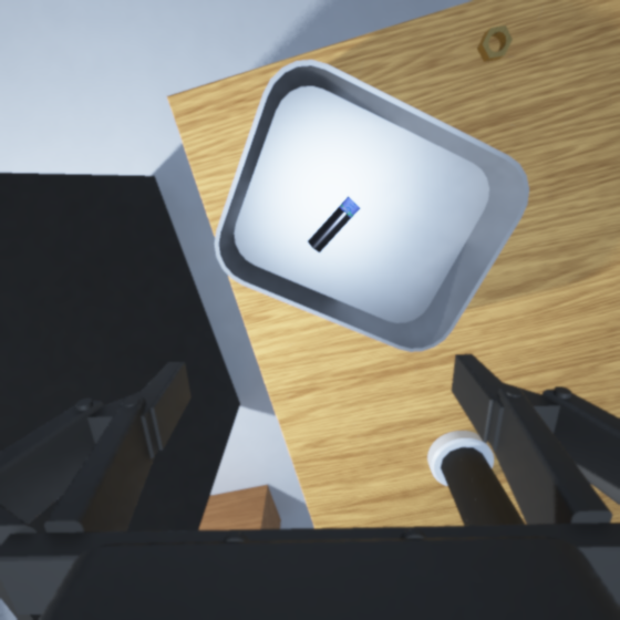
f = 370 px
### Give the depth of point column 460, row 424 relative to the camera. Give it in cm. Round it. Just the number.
53

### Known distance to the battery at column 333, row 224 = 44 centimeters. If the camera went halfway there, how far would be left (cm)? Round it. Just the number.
22

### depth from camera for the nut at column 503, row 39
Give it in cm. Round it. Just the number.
39

